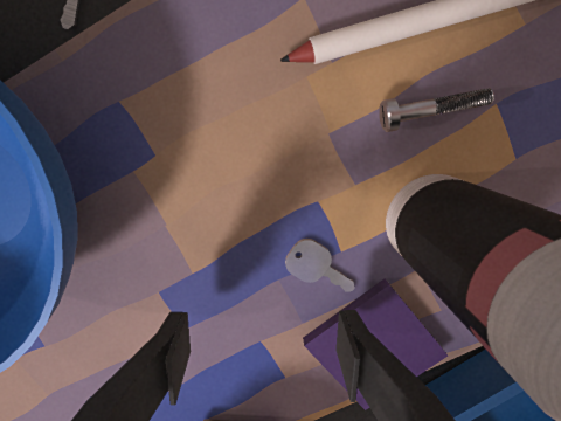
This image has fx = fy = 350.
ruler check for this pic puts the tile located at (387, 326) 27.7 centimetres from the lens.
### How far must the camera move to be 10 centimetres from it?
17.7 centimetres.

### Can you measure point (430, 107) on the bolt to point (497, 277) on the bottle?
About 12.8 centimetres.

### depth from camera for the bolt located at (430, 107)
About 22.8 centimetres.

